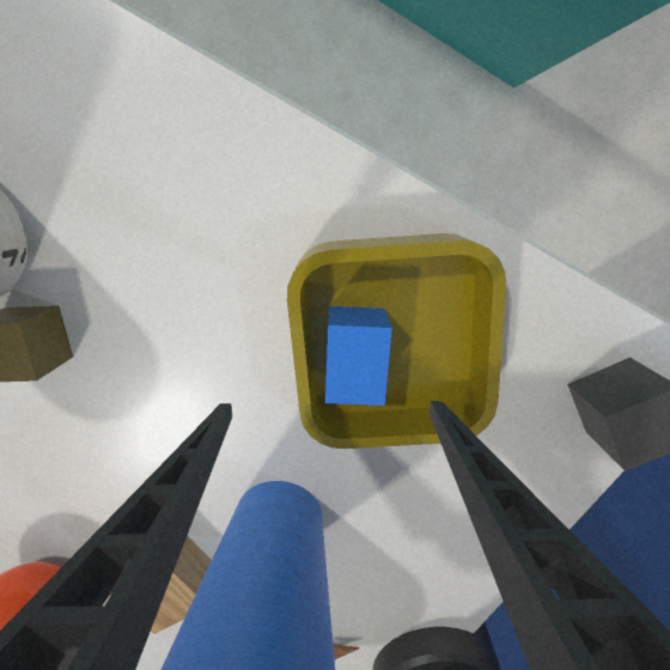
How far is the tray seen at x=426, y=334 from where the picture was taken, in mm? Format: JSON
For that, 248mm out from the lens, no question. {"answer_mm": 248}
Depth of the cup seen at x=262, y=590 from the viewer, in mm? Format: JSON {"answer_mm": 202}
